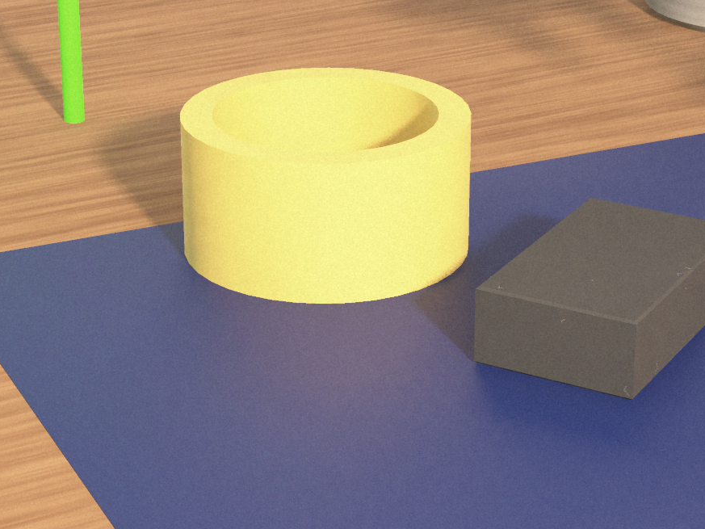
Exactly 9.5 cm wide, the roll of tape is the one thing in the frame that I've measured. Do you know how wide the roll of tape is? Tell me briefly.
9.5 cm wide.
